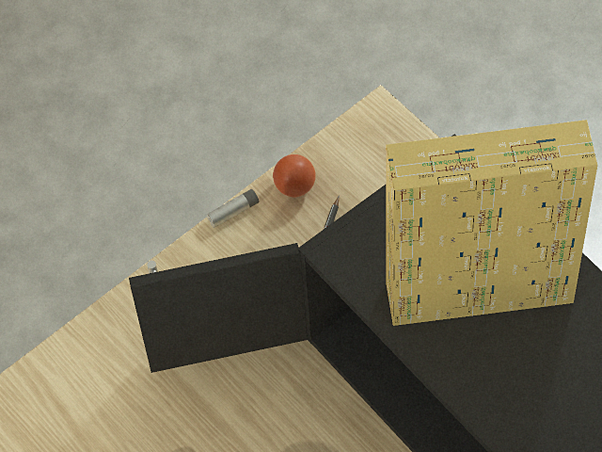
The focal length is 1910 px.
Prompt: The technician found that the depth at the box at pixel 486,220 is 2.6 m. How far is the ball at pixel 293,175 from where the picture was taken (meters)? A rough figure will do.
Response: The depth is 3.2 m.

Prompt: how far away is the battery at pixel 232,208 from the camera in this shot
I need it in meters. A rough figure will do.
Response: It's 3.3 m away.

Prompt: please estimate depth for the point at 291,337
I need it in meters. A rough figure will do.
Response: It's 3.1 m away.

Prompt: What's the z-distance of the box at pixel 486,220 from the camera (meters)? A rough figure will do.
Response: The answer is 2.6 m.

